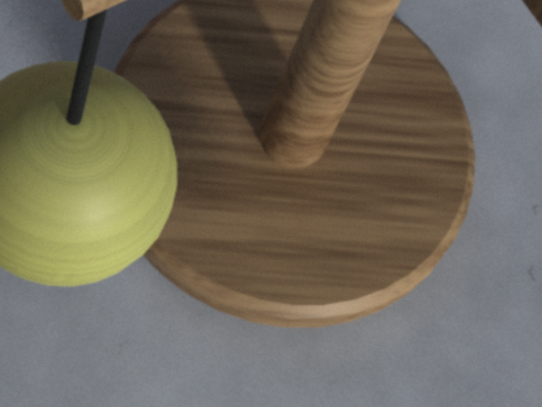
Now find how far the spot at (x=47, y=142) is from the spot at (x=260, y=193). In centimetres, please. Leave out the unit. 13.5
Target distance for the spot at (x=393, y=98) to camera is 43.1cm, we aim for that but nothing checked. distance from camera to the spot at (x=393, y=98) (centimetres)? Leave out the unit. 60.7
